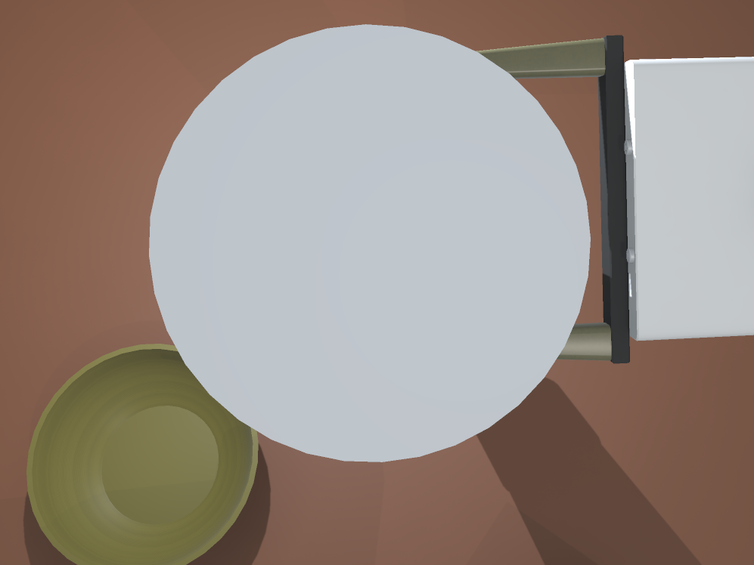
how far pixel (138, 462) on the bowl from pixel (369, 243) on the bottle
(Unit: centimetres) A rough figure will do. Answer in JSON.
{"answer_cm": 46}

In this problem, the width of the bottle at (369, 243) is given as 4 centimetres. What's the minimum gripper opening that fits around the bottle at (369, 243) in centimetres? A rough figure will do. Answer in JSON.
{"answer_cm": 4}

